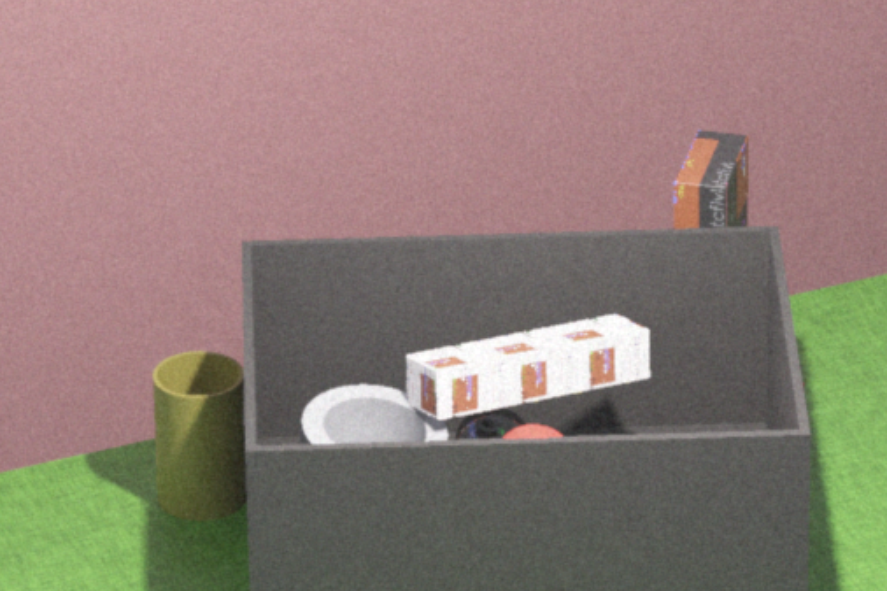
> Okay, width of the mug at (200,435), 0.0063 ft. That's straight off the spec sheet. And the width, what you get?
0.0063 ft can't be right. It looks like about 0.2 ft.
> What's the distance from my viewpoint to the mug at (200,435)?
16.6 ft
